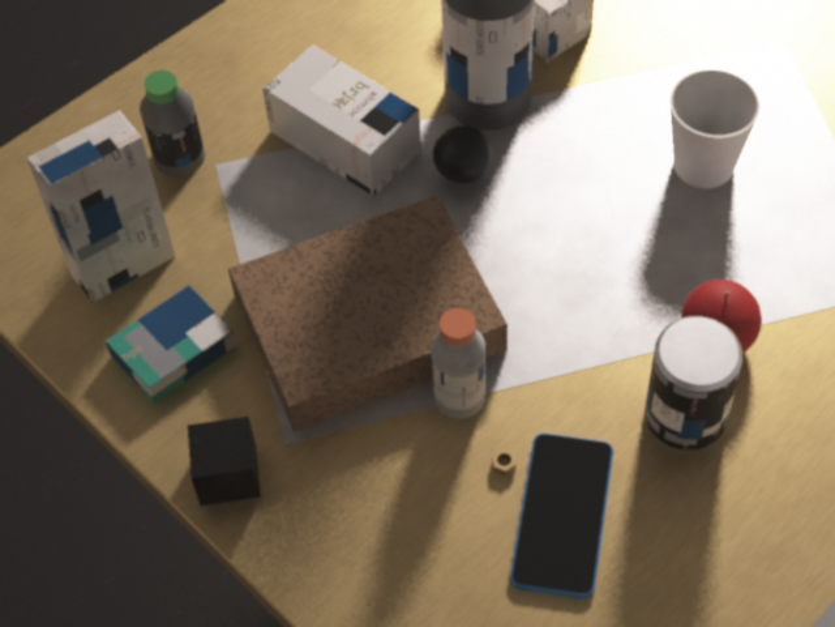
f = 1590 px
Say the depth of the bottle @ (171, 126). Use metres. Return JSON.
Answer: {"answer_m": 1.49}
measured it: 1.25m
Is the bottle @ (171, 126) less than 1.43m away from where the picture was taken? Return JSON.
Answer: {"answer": true}
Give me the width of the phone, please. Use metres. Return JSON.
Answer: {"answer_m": 0.06}
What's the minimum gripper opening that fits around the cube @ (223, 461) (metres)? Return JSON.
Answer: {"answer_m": 0.05}
